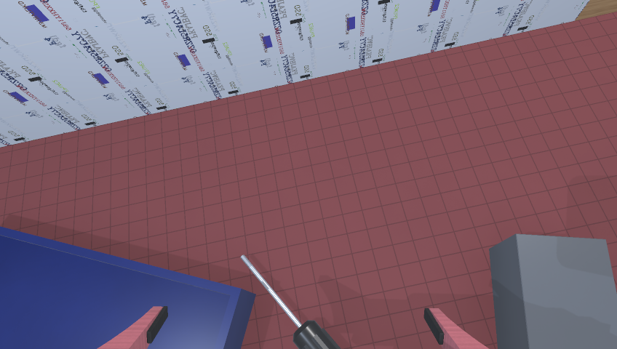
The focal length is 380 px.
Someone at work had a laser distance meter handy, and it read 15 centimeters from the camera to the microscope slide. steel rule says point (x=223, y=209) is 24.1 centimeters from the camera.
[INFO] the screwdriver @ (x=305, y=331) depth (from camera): 19.5 centimeters
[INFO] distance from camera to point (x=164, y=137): 26.5 centimeters
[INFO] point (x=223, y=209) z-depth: 24.1 centimeters
